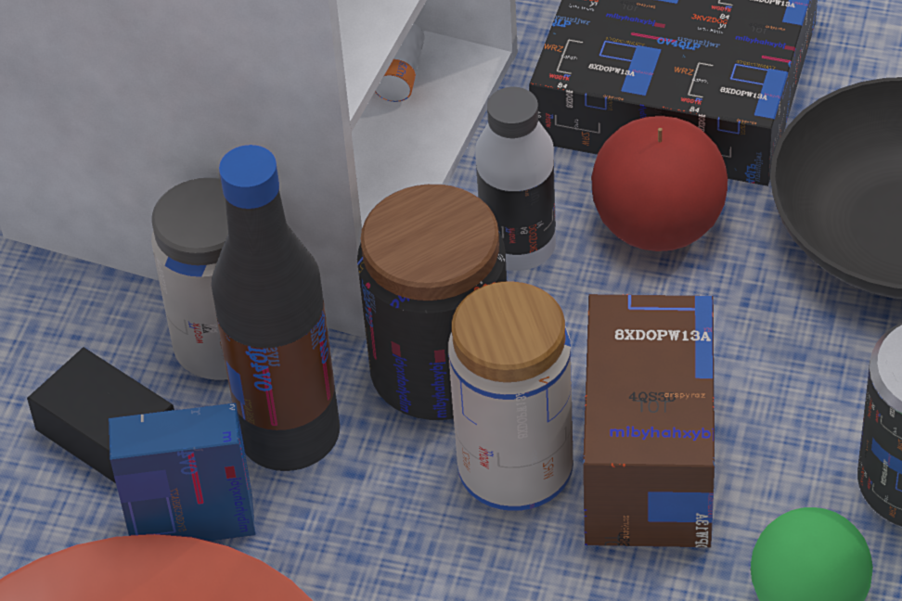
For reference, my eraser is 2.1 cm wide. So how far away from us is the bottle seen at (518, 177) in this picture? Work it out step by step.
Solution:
Real span ≈ 4.6 cm
Edge pixels: (476, 180), (553, 176)
Span in pixels = √((553 − 476)² + (180 − 176)²) = 77 px
Focal length ≈ 2630 px
Distance = focal length × real span / span in pixels = 2630 × 4.6 / 77 = 157.1 cm
